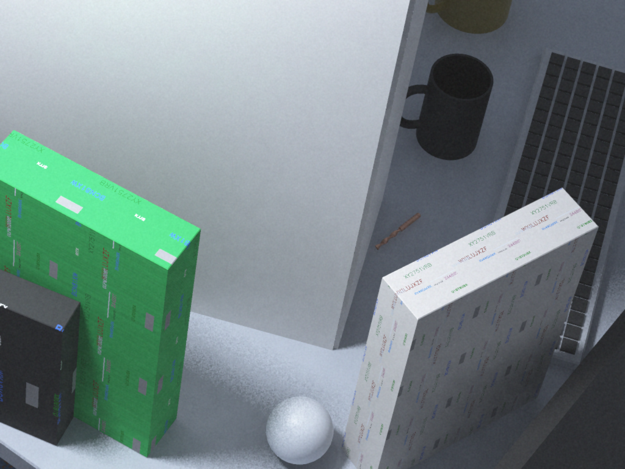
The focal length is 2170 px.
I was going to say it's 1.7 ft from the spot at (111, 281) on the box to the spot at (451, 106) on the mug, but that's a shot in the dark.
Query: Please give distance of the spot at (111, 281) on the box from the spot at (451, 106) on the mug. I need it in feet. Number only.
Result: 1.8
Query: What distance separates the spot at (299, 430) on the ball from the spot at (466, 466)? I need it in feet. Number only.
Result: 0.6
